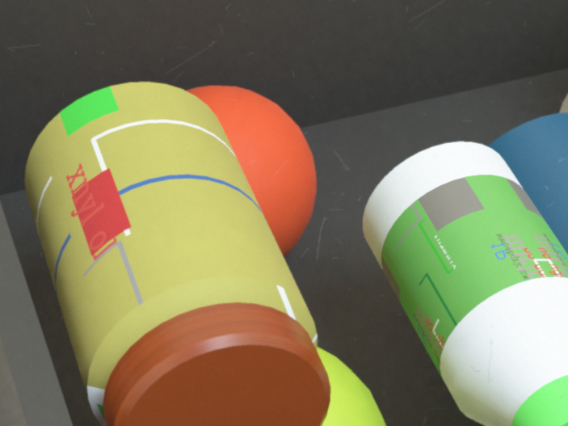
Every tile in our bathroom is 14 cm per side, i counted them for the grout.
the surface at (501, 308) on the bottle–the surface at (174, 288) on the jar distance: 9.5 cm
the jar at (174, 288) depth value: 40.9 cm
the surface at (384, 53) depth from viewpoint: 62.9 cm
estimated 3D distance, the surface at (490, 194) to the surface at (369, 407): 6.9 cm
